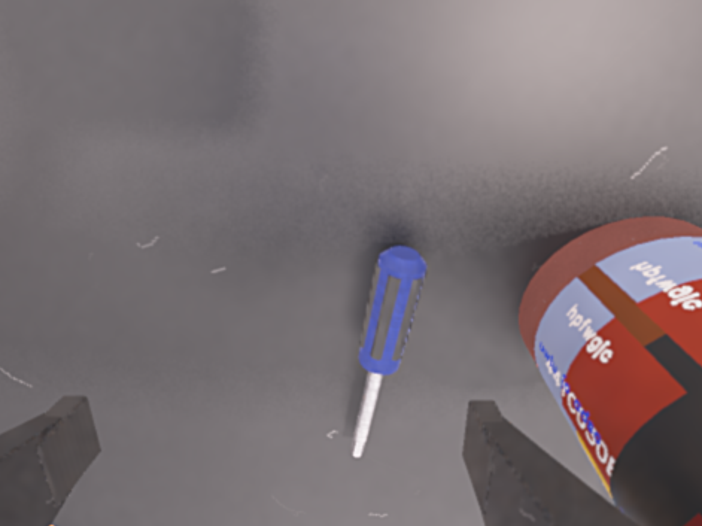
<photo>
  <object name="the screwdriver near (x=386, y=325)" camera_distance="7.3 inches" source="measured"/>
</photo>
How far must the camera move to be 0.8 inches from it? 6.5 inches.
